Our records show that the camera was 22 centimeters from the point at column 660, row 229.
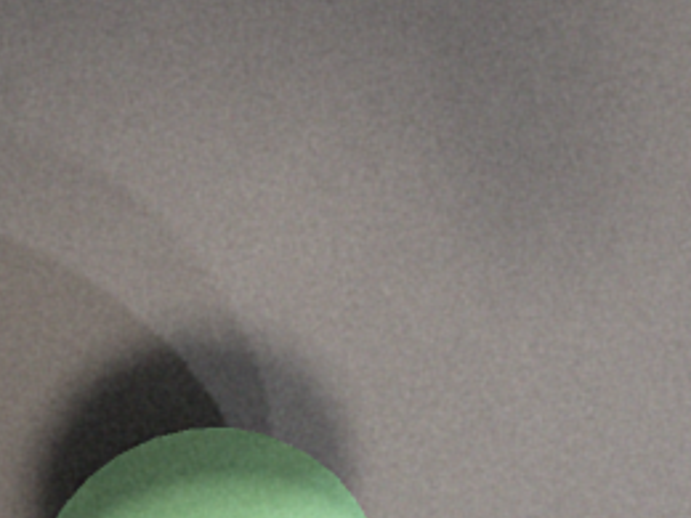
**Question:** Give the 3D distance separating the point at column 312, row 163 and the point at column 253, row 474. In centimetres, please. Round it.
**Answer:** 5 centimeters

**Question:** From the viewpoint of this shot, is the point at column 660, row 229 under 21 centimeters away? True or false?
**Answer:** false

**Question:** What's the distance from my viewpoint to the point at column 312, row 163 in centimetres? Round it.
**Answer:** 20 centimeters

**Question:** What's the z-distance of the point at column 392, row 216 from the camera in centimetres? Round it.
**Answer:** 21 centimeters

